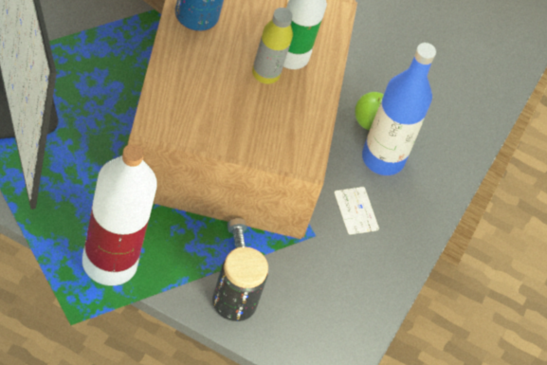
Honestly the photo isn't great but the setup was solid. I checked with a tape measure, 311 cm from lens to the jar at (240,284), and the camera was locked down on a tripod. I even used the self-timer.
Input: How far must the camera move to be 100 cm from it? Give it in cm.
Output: Going by the figure you gave, it's 211 cm.
